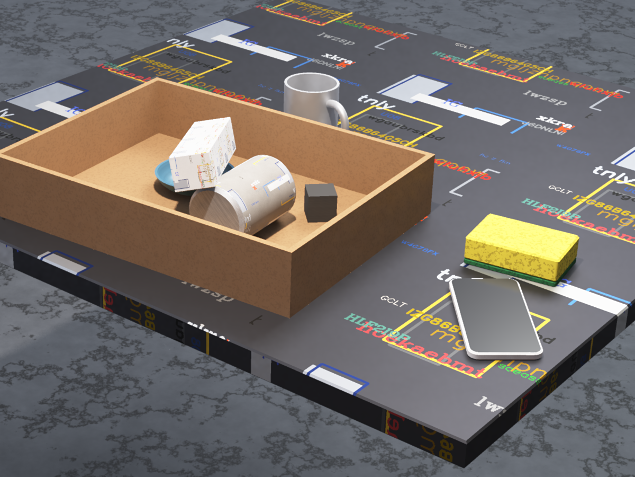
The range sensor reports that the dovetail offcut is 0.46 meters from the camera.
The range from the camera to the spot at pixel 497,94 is 2.1 meters.
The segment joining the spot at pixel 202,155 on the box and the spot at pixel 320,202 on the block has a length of 0.17 meters.
